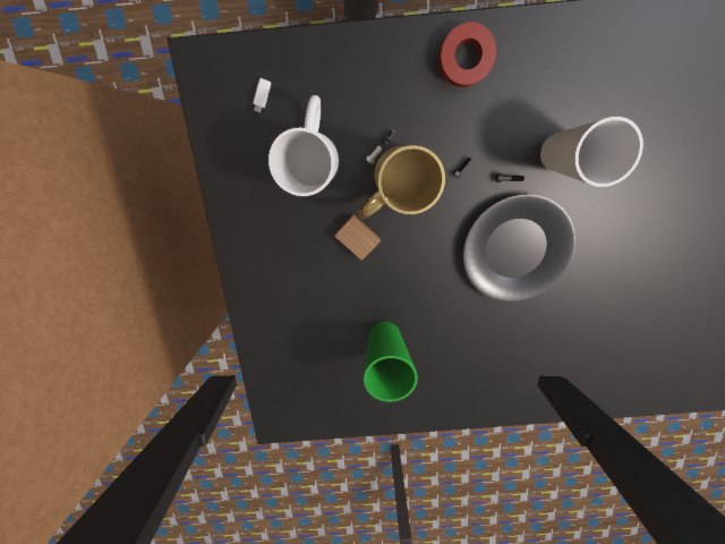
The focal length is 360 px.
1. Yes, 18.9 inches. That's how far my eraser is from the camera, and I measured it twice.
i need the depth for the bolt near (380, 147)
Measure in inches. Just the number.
18
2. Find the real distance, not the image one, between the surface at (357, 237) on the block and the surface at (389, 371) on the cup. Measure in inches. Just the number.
7.6
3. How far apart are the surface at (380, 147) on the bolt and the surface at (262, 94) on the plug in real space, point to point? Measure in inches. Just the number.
6.1
